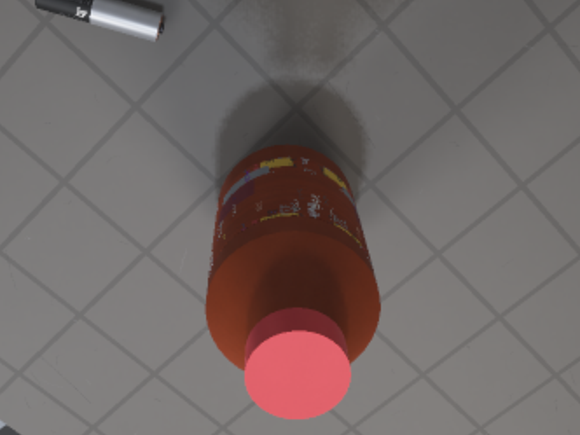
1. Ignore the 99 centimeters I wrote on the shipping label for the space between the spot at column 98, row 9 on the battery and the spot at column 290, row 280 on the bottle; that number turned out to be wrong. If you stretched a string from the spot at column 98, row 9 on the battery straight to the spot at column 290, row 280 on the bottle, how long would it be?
~12.7 centimeters
